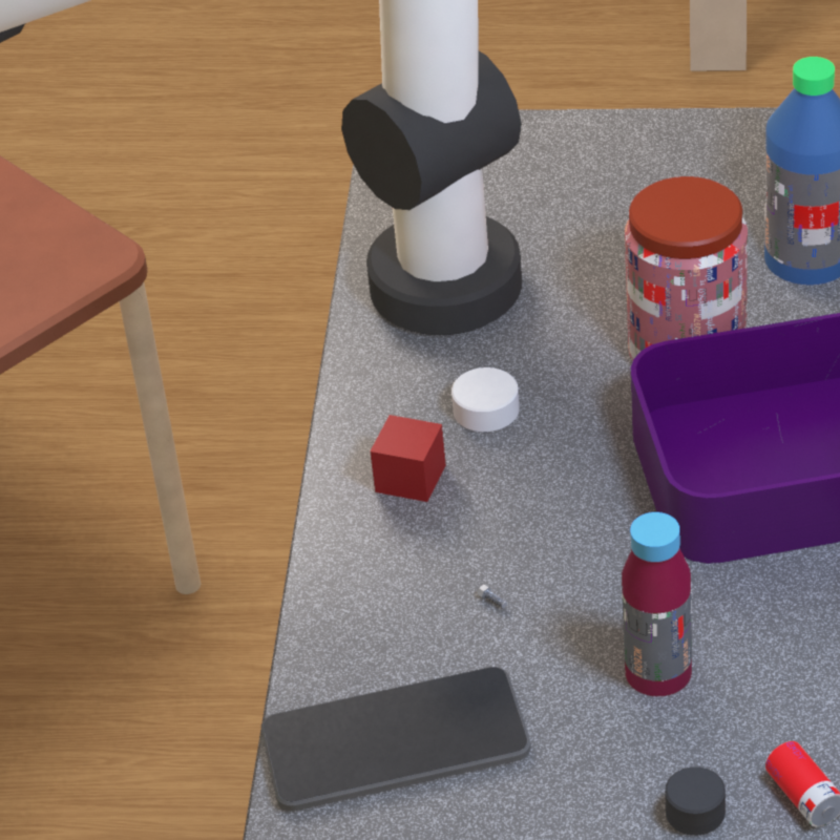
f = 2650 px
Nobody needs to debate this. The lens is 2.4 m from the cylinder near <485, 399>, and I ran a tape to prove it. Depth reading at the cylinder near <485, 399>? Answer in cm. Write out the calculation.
Distance ≈ 240.0 cm, as given
Answer: 240.0 cm
